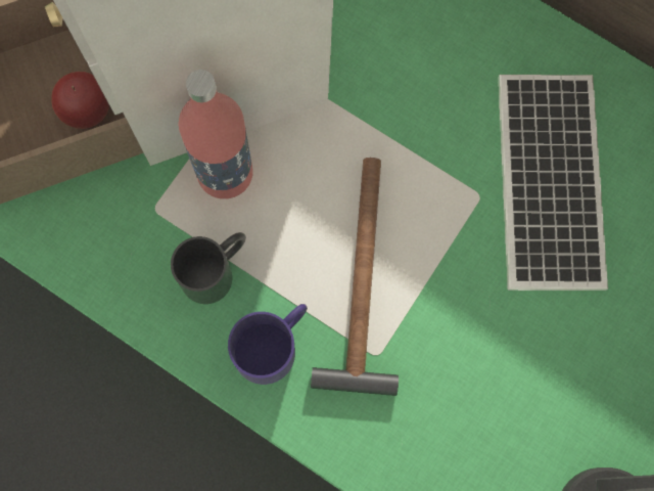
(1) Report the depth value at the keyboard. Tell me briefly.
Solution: It's 1267 mm away.
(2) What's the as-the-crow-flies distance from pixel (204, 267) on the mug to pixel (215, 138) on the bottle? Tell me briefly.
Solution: 231 mm
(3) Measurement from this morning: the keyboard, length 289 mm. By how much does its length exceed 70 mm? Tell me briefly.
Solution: It works out to 219 mm.
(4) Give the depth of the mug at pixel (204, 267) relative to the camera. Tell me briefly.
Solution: 1195 mm.
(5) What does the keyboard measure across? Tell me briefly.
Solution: 125 mm wide.
